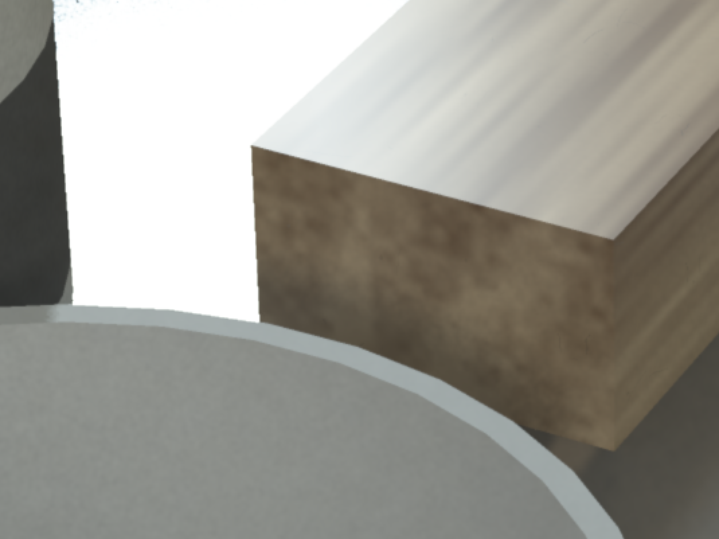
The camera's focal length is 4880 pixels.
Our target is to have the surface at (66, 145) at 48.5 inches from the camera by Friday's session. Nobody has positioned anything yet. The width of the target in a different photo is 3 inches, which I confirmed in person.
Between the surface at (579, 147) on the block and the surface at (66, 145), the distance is 2.8 inches.
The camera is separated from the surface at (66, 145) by 20.4 inches.
